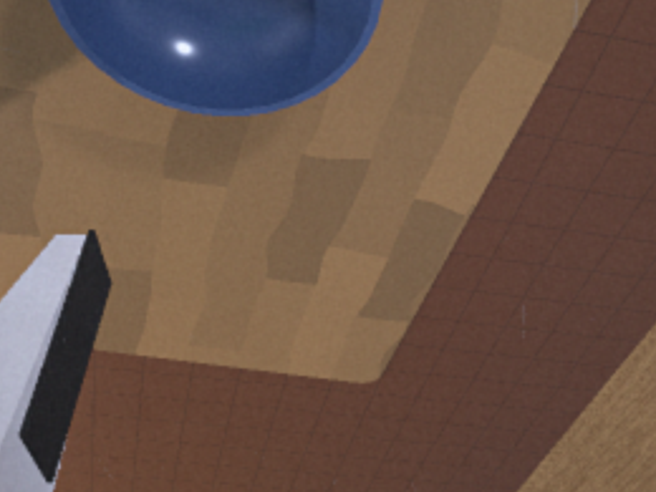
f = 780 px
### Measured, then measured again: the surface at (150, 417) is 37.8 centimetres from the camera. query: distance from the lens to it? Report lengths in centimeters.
37.8

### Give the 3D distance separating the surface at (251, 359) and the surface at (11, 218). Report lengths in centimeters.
11.7

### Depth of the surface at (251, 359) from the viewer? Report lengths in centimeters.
33.9

